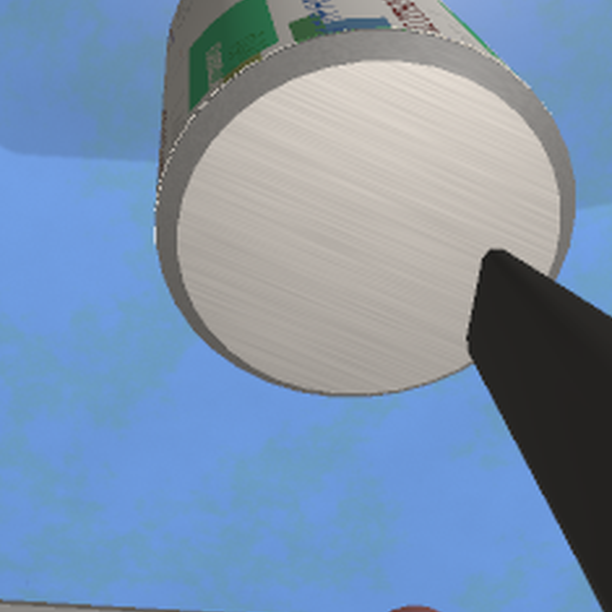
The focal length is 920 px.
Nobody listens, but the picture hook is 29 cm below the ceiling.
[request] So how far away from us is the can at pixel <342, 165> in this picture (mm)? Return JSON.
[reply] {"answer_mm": 157}
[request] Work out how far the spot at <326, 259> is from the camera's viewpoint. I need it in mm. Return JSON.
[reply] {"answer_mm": 167}
